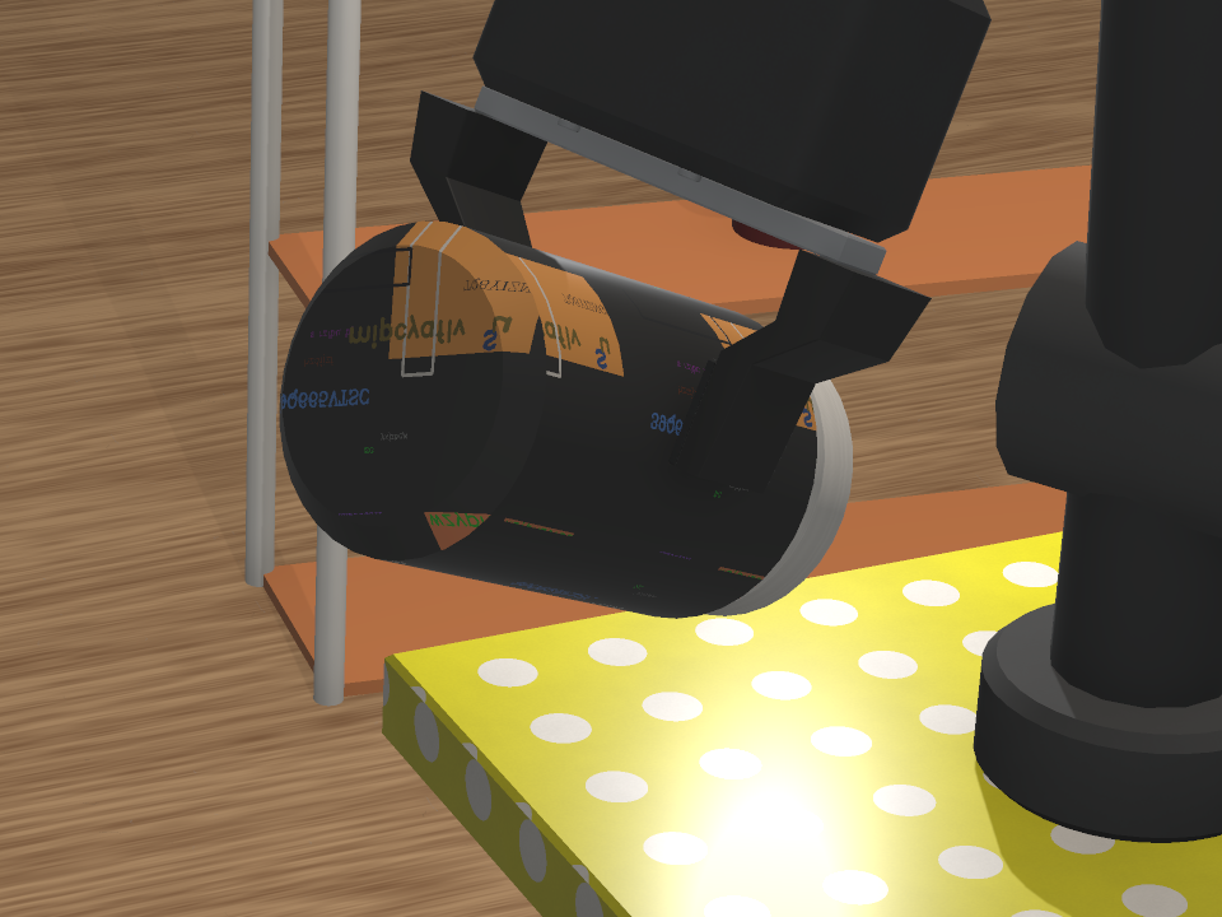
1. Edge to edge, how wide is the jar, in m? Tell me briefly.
Looks like 0.066 metres.
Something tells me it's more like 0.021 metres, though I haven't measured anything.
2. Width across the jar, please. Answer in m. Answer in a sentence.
That'd be about 0.066 metres.
